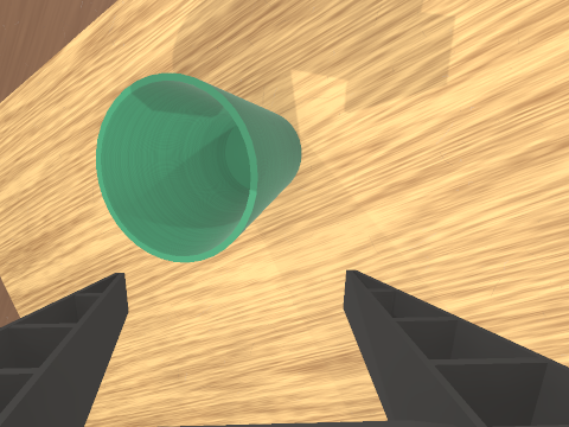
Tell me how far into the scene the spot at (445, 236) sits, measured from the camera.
approximately 245 millimeters

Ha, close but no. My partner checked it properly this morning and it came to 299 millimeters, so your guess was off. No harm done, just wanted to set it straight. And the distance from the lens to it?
299 millimeters

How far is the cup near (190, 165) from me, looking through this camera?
approximately 288 millimeters

